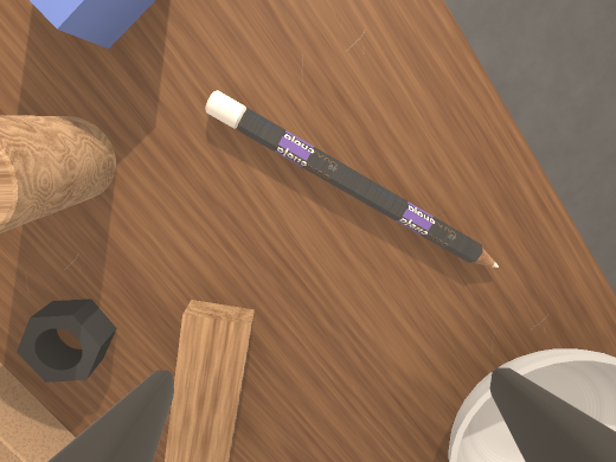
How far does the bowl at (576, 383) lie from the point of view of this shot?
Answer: Somewhere near 0.208 m.
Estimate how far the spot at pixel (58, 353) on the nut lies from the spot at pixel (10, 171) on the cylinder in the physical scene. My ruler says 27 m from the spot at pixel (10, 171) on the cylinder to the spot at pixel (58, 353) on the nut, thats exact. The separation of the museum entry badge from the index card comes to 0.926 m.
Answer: 27 m can't be right. It looks like about 0.115 m.
